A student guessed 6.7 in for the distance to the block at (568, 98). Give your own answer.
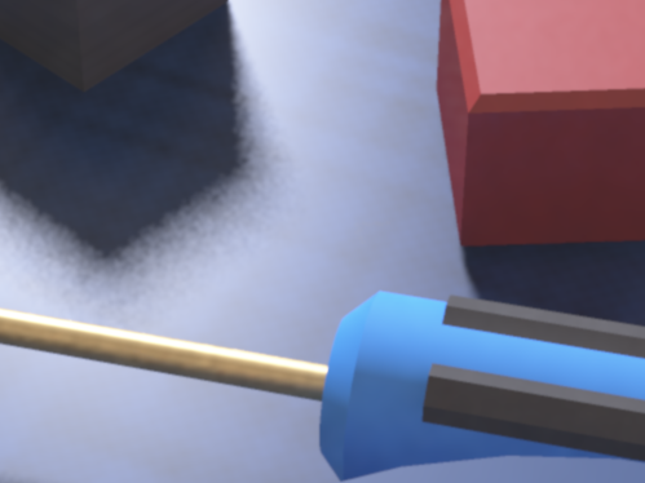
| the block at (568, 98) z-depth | 9.5 in |
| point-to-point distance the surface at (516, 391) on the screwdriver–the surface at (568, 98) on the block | 1.6 in |
